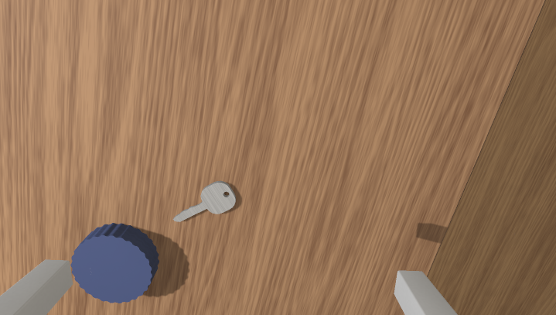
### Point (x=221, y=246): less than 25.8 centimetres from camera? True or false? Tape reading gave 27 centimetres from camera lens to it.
false

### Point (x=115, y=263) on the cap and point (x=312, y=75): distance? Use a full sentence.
Measured point to point, point (x=115, y=263) on the cap and point (x=312, y=75) are 19.7 centimetres apart.

